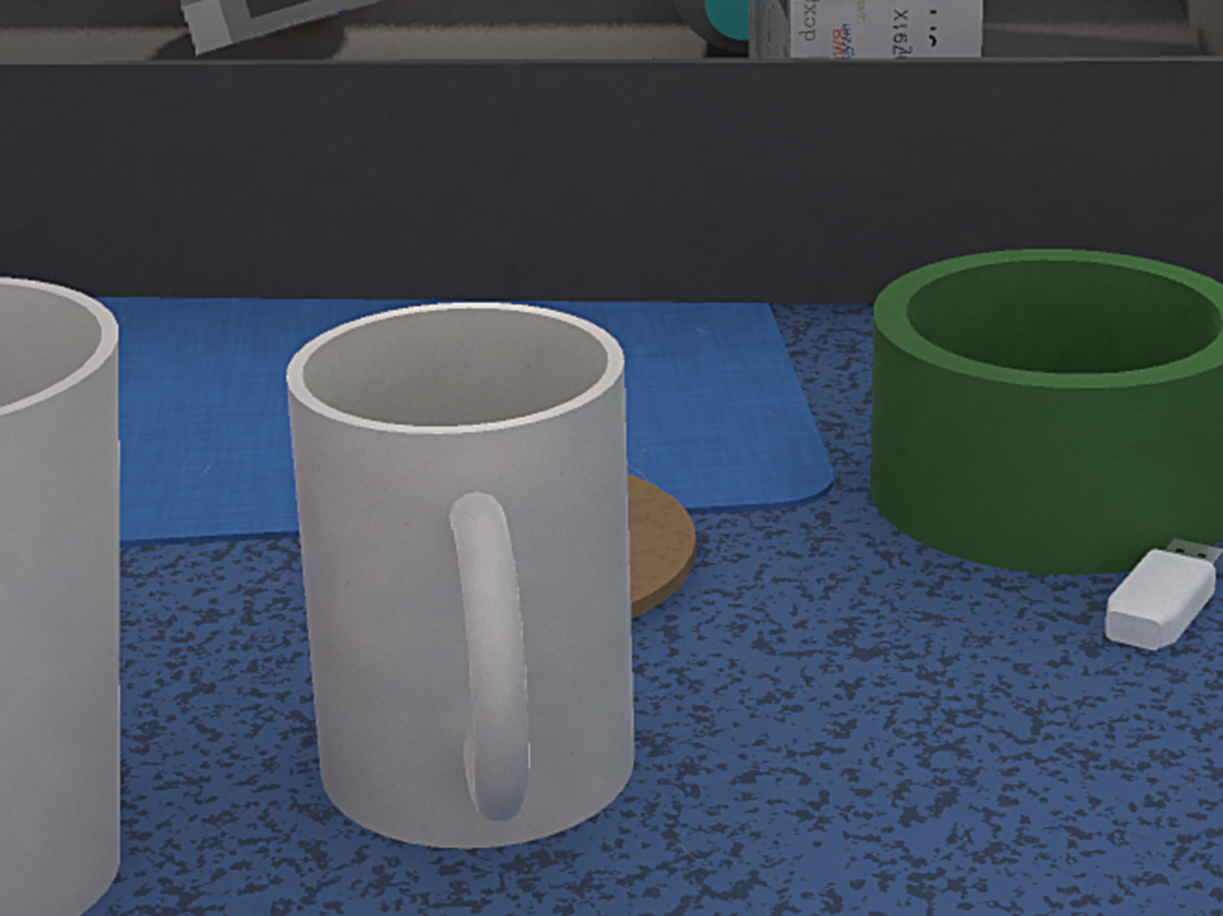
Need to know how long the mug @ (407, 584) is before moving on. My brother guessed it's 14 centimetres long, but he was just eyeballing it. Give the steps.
Depth ≈ 48.8 cm
Endpoints: (452, 303), (473, 846)
Apparent span = √((473 - 452)² + (846 - 303)²) = 543 px
Focal length ≈ 2430 px
Actual span = depth × apparent span / focal length = 48.8 × 543 / 2430 = 10.9 cm
